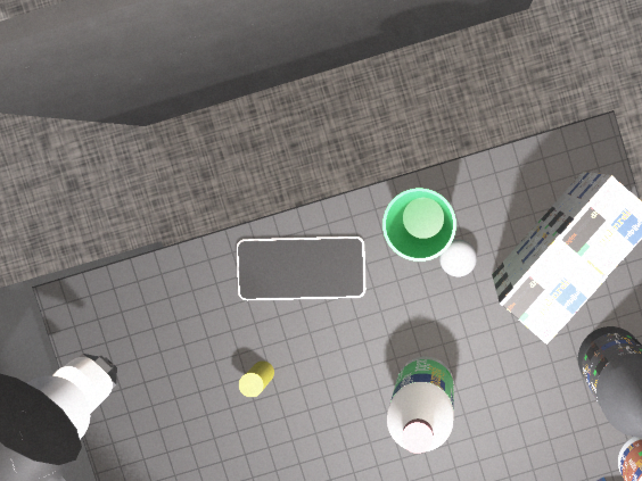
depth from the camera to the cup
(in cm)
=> roughly 110.3 cm
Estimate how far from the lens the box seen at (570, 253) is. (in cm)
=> roughly 89.1 cm
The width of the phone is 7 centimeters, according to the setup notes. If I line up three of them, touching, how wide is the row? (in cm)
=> 21 cm
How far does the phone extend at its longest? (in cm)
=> roughly 14.6 cm
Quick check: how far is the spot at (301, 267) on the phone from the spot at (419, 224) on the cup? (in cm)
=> roughly 14.6 cm
